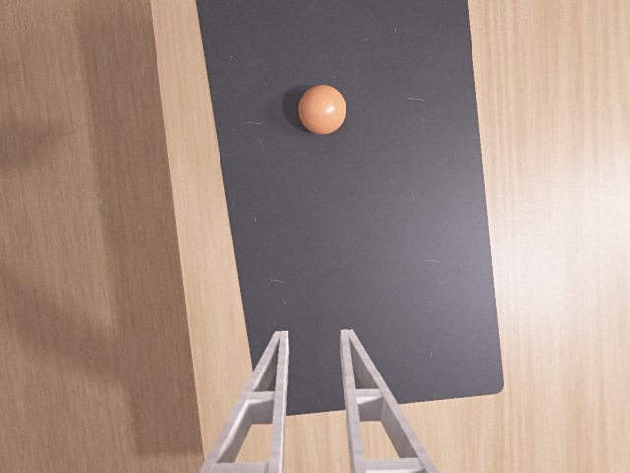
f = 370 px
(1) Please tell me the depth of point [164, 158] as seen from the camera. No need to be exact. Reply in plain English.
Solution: I'd estimate 1.09 m.
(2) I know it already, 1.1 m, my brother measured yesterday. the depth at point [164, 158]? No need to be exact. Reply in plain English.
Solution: That's 1.1 m.
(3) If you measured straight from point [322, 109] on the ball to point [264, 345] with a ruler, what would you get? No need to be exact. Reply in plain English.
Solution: I get 0.24 m.
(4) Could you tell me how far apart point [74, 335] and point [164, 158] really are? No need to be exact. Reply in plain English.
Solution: 0.62 m
